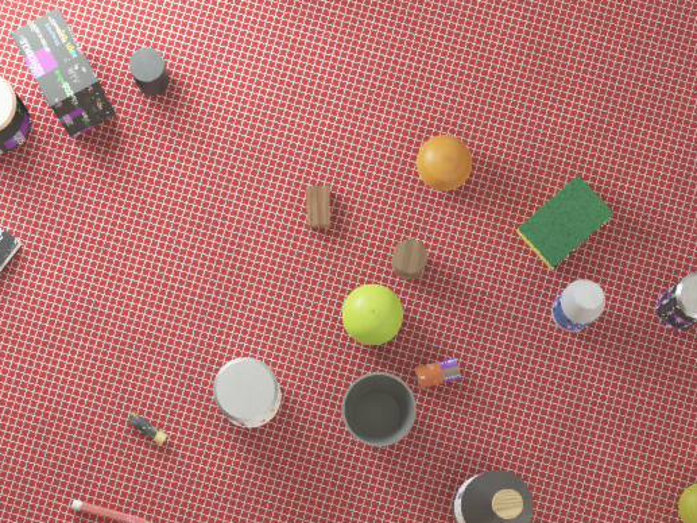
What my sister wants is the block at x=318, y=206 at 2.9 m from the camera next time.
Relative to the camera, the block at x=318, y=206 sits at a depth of 2.19 m.
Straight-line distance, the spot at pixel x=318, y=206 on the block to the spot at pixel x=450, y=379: 0.26 m.
